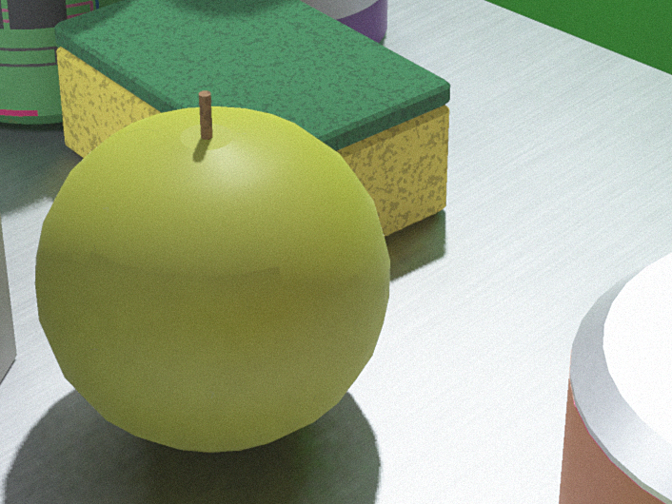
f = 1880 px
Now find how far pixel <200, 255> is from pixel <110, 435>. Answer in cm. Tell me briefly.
Estimated: 6.7cm.
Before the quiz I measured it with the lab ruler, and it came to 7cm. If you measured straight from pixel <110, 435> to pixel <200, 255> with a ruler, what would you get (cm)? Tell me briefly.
It comes to 7cm.
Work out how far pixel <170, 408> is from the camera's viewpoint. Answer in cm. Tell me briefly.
Depth: 39.8cm.
